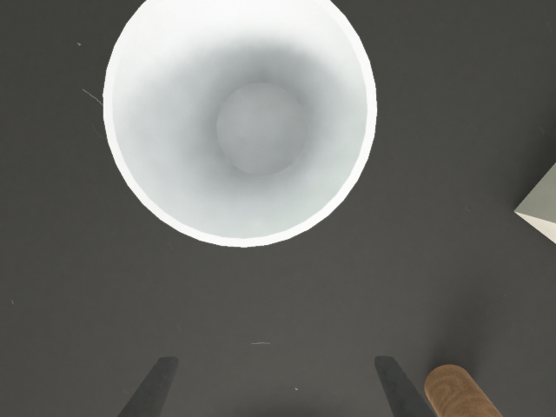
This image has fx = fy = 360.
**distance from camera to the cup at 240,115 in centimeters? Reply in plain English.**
It's roughly 22.7 cm from the lens.

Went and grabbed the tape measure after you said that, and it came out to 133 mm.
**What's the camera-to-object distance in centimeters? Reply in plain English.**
It's 13.3 cm.

